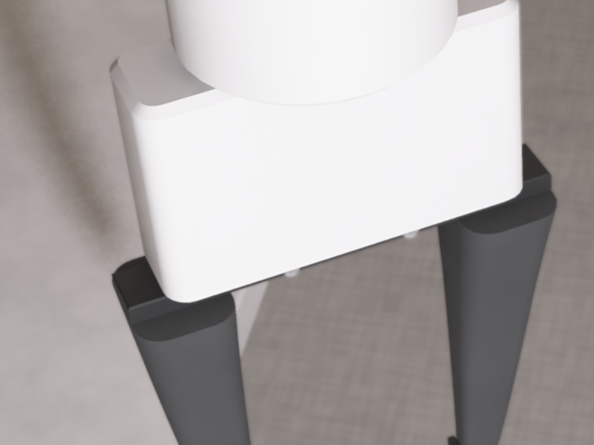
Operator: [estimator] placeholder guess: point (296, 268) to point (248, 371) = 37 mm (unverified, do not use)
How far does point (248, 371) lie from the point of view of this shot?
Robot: Maybe 1655 mm.
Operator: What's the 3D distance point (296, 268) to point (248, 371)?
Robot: About 1170 mm apart.
